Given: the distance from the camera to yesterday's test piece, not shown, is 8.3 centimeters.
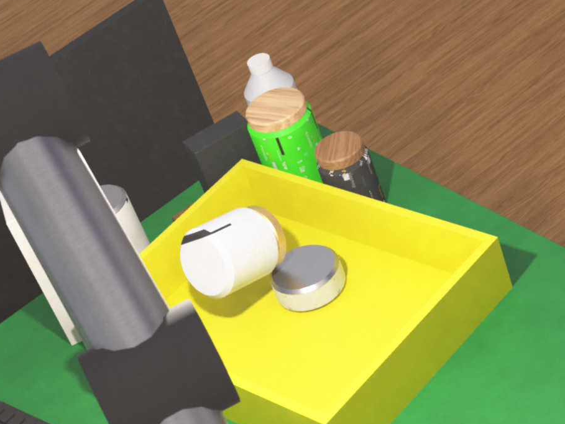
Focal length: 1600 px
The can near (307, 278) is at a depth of 183.9 centimeters.
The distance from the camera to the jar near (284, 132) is 195 centimeters.
